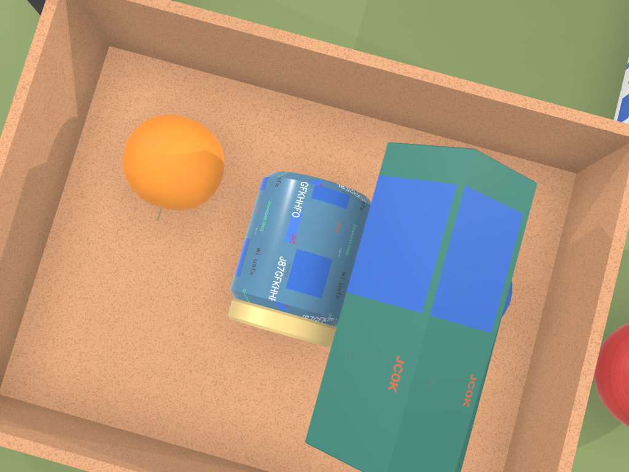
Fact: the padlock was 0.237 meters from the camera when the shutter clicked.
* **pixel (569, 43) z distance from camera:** 0.641 meters
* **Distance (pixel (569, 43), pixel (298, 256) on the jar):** 0.295 meters
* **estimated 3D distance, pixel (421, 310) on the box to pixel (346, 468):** 0.187 meters
